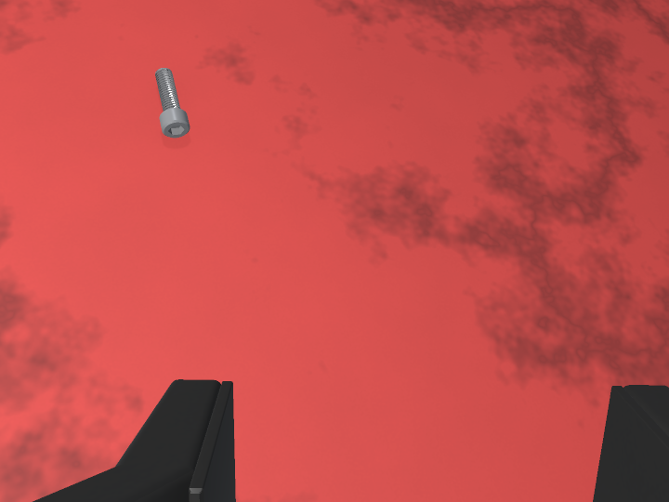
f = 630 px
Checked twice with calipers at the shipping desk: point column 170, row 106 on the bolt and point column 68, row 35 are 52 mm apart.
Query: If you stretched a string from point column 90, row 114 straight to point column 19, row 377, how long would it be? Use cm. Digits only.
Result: 9.2
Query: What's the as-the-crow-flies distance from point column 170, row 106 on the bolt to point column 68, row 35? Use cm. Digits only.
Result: 5.2
